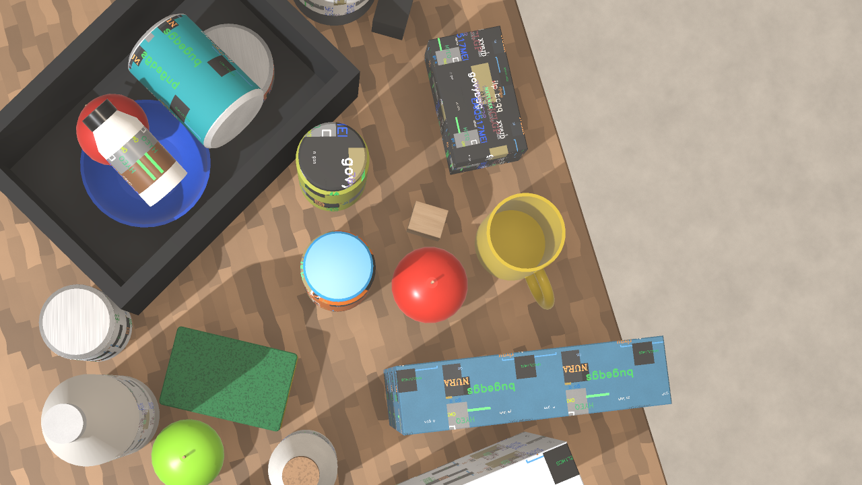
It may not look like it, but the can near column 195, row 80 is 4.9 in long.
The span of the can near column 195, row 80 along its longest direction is 4.9 in.
